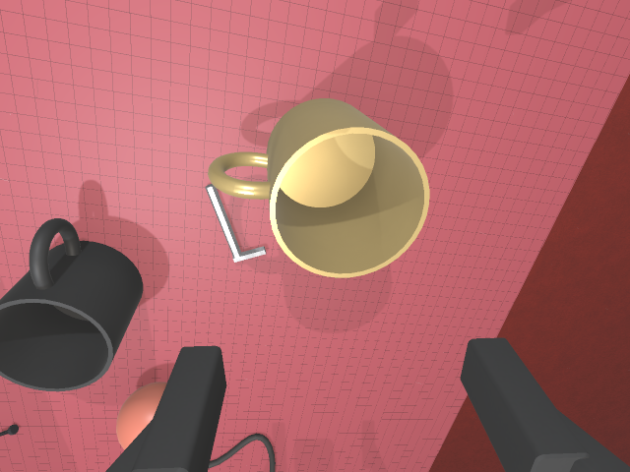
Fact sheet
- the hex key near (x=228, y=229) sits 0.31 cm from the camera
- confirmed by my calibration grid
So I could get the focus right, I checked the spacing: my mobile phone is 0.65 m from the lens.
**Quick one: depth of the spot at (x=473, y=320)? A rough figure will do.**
Around 0.4 m.

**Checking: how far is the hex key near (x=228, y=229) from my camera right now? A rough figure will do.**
About 0.31 m, going by the photo. Is 0.31 cm a typo?

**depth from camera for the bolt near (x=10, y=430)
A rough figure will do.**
0.38 m, roughly.

